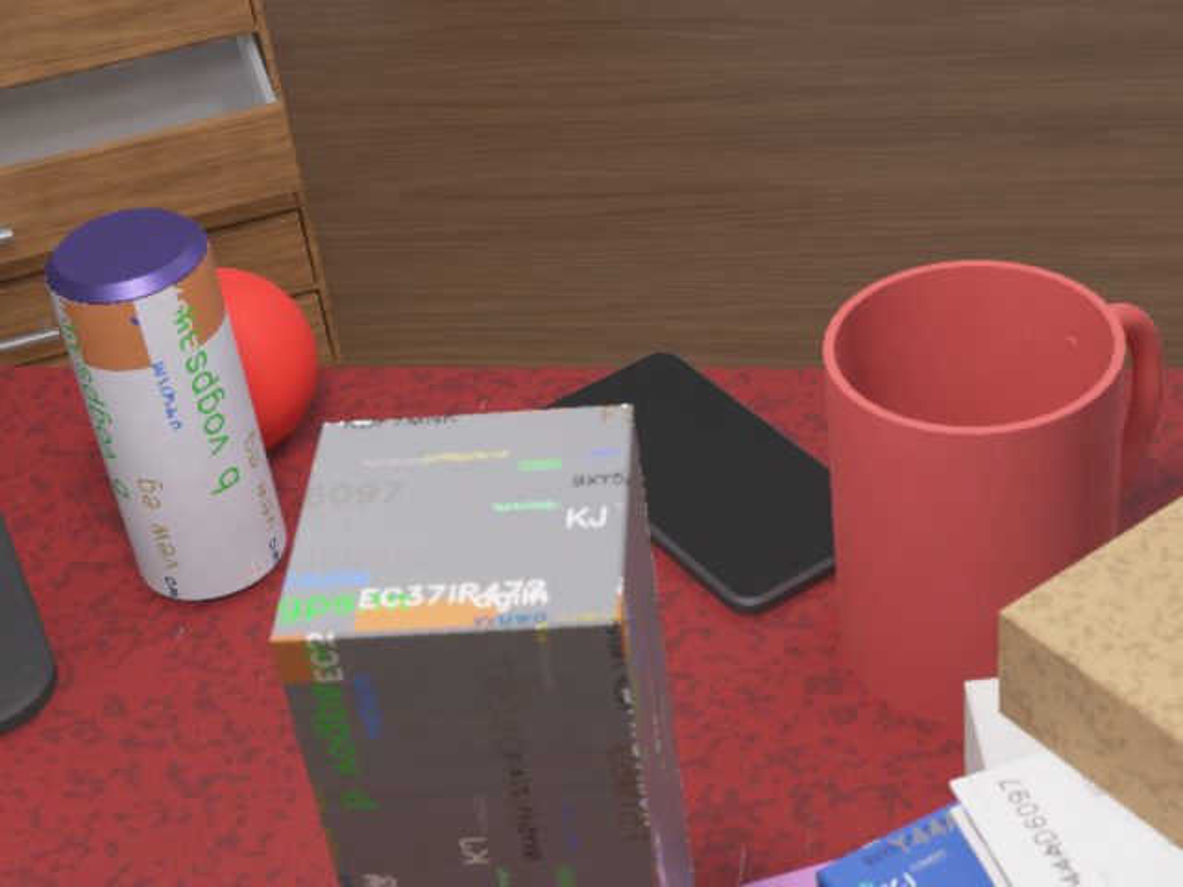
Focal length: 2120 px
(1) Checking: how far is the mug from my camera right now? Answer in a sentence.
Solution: The camera is 59.6 cm from the mug.
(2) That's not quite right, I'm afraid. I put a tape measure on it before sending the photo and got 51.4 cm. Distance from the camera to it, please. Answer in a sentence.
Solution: It's 51.4 cm away.
